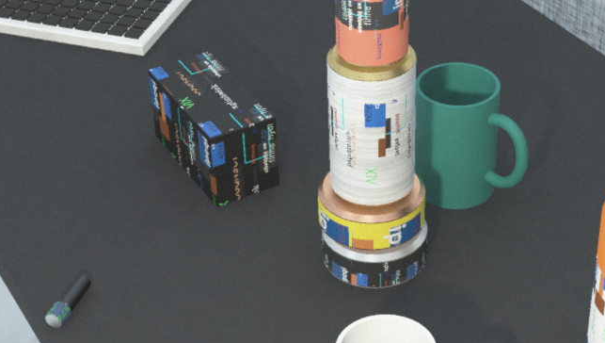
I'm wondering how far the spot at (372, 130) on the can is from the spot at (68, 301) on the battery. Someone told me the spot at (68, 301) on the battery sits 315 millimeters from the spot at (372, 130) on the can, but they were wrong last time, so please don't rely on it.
~275 millimeters
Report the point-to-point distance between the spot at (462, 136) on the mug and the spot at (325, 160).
~157 millimeters
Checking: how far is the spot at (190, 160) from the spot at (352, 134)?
~230 millimeters
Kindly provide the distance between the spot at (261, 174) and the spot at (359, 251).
~153 millimeters
